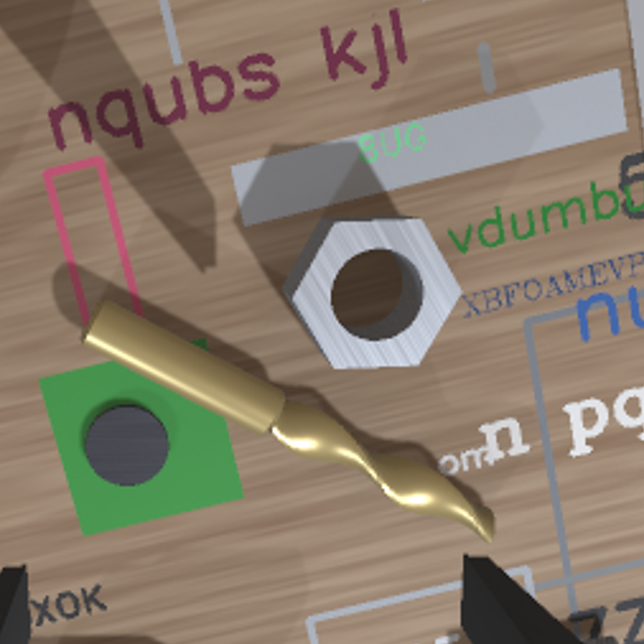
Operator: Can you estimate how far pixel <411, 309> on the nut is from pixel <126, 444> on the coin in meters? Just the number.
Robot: 0.074
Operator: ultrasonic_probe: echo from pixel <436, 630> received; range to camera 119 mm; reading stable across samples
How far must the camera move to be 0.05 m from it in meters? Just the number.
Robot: 0.069
